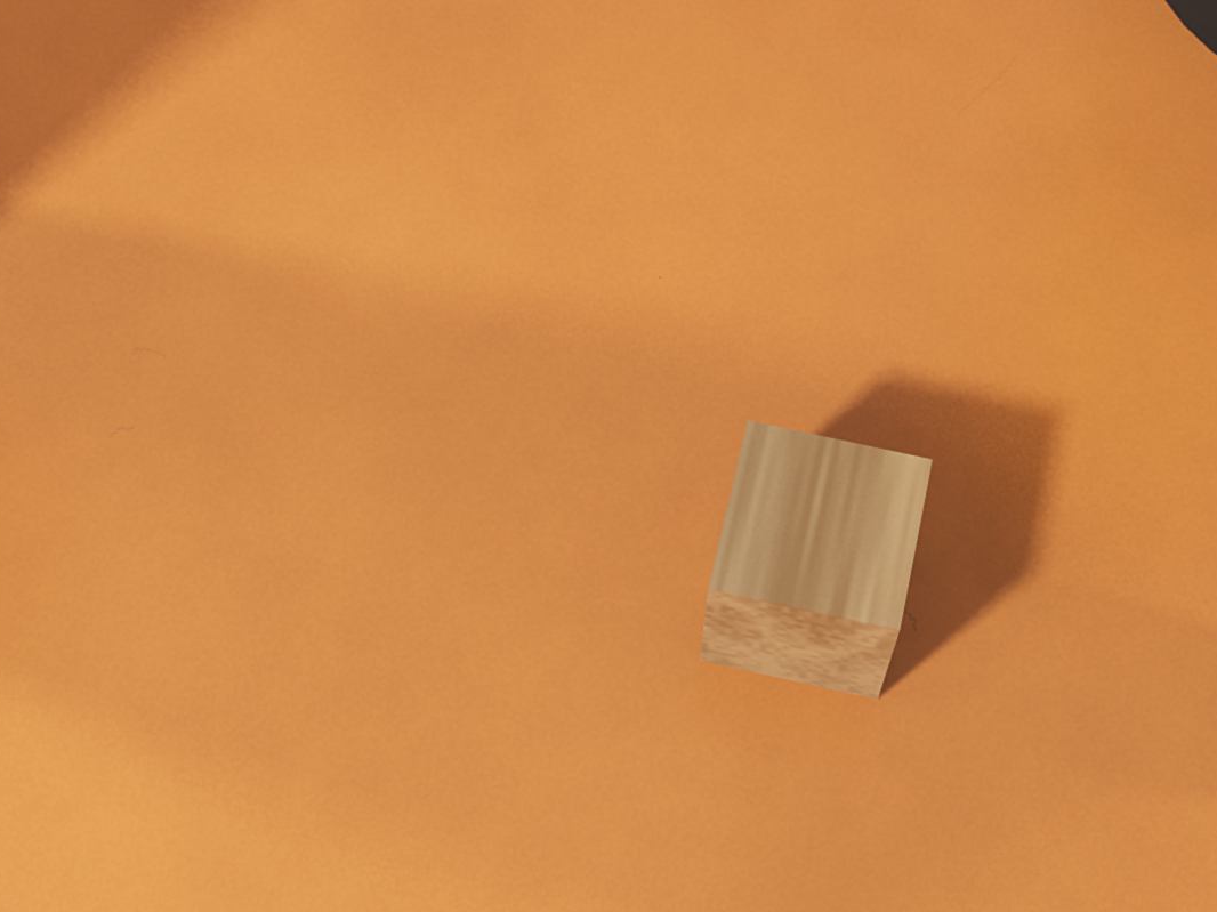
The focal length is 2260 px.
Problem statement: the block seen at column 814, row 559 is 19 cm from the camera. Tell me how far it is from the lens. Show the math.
Distance from the camera = 19.0 cm (your figure)
There's nothing to calculate: the depth is 19.0 cm.
